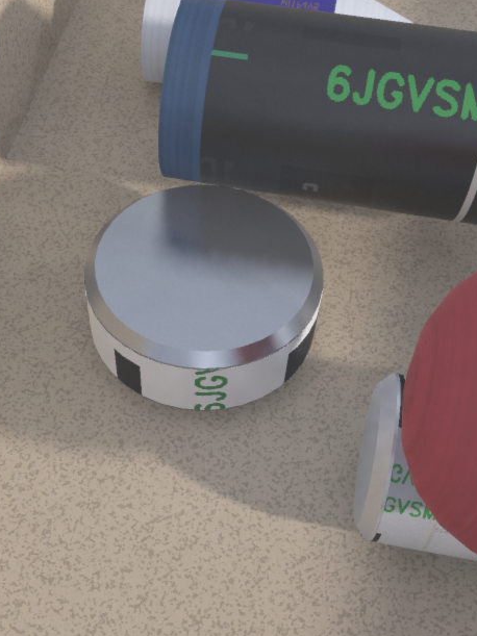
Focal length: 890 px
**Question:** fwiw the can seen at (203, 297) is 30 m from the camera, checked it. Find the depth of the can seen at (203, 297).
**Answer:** I think there's been a mix-up: it looks like 30.4 cm, not 30 m.

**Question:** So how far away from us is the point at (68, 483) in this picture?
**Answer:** 29.6 cm

